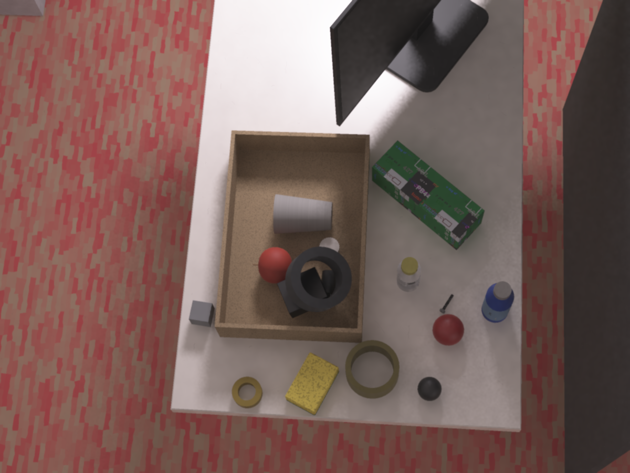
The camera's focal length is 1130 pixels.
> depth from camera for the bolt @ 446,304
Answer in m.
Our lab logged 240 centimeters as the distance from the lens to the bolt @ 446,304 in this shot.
2.4
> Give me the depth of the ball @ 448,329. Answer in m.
2.32
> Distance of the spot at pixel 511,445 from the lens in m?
3.11
